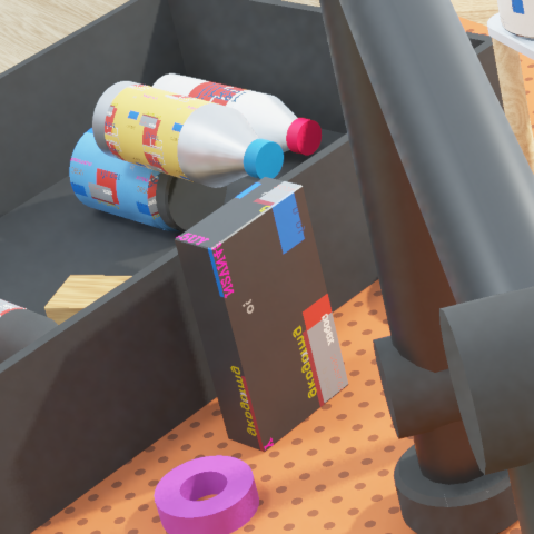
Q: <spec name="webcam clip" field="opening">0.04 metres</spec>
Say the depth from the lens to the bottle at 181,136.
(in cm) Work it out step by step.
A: True size ≈ 6.2 cm
Edges: (177, 176), (199, 99)
Size in the image = √((199 − 177)² + (176 − 99)²) = 80 px
Focal length ≈ 1980 px
Distance = focal length × true size / size in the image = 1980 × 6.2 / 80 = 153.4 cm
